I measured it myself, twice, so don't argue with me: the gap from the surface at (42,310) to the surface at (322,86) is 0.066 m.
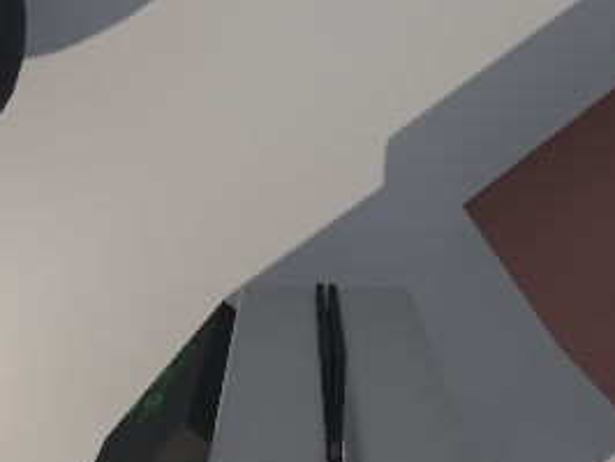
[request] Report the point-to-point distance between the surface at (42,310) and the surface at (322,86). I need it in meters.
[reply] 0.066 m
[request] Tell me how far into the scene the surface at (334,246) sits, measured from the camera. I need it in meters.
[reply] about 0.094 m
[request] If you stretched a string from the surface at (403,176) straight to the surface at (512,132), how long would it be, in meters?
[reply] about 0.018 m
